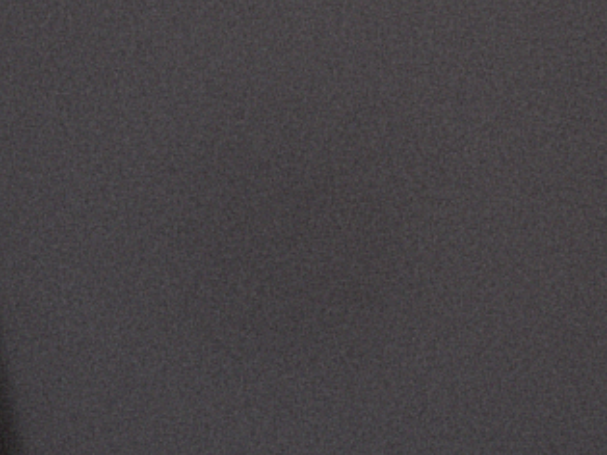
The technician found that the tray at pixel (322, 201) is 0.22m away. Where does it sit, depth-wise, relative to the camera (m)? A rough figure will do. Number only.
0.22

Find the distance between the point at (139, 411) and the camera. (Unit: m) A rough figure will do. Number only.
0.22

